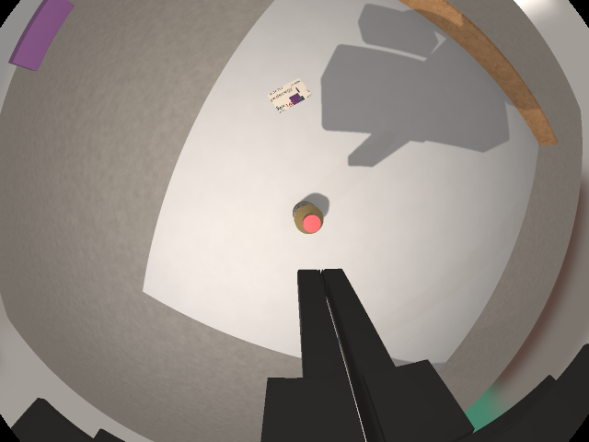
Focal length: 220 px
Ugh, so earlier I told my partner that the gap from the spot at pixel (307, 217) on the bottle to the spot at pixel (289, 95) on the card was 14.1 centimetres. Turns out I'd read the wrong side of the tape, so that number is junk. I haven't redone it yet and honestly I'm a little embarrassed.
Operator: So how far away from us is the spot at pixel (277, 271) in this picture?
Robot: approximately 50.5 centimetres
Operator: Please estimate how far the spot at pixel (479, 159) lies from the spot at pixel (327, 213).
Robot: approximately 52.3 centimetres
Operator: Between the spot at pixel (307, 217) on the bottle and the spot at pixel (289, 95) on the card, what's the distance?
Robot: approximately 28.4 centimetres
